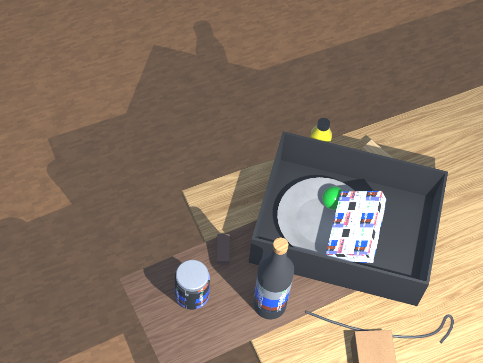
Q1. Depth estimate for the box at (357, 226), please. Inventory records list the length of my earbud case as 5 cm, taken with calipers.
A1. 207 cm

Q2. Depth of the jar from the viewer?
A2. 197 cm

